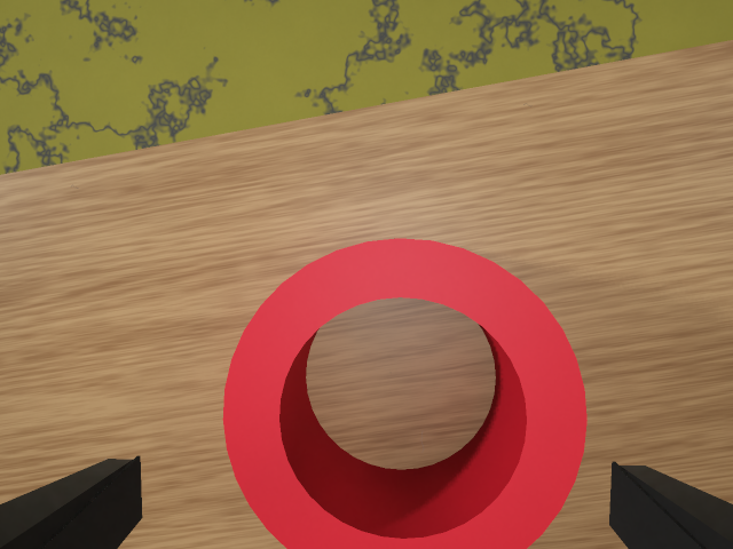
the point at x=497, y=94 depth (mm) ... 195
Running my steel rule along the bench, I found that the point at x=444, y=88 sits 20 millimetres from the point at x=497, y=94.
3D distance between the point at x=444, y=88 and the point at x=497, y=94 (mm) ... 20
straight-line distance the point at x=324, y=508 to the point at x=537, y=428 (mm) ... 70
